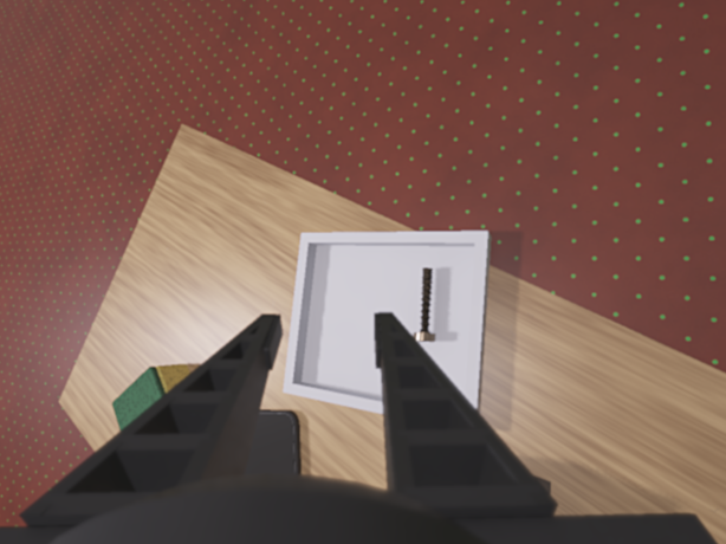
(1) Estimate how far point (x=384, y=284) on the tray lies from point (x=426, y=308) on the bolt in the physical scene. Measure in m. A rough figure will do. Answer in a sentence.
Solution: In the real scene, point (x=426, y=308) on the bolt and point (x=384, y=284) on the tray are separated by 0.04 m, point to point.
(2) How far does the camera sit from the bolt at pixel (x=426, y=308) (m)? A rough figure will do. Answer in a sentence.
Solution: The bolt at pixel (x=426, y=308) has a depth from the camera of 0.26 m.
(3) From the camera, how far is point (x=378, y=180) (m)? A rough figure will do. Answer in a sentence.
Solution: The distance from the camera to point (x=378, y=180) is 0.31 m.
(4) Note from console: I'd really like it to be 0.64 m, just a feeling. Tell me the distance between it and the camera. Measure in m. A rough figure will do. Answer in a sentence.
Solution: The depth at point (x=378, y=180) is 0.31 m.
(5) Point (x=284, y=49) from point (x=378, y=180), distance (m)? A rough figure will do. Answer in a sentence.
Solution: As the crow flies, point (x=284, y=49) to point (x=378, y=180) is 0.18 m.
